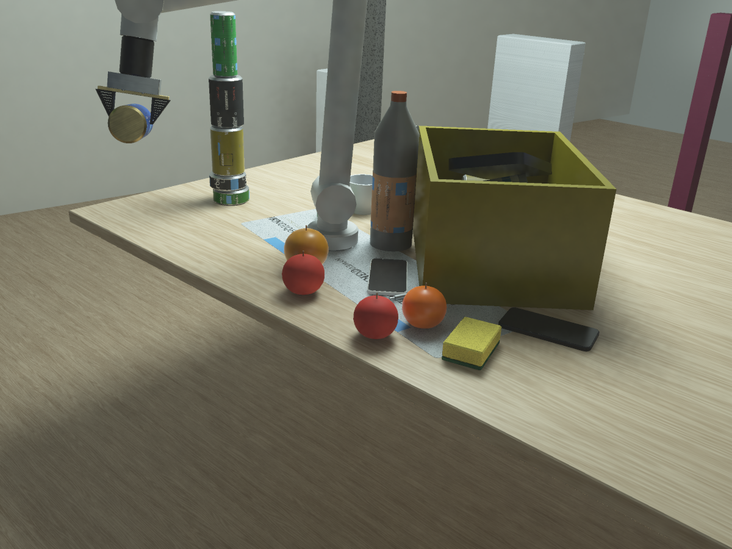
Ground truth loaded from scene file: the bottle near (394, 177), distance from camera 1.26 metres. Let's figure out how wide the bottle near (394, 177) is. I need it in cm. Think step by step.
Depth ≈ 126.0 cm (as stated)
Endpoints: (373, 169), (416, 172)
Span in pixels = √((416 - 373)² + (172 - 169)²) = 43 px
Focal length ≈ 710 px
Actual span = depth × span in pixels / focal length = 126.0 × 43 / 710 = 7.6 cm
